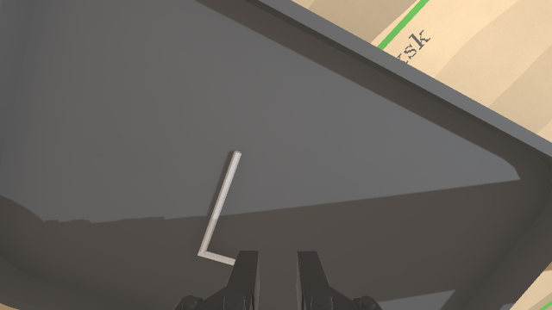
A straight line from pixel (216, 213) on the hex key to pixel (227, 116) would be 5.7 cm long.
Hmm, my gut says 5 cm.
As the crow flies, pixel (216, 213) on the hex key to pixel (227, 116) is 5.7 cm.
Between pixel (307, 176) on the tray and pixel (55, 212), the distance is 14.8 cm.
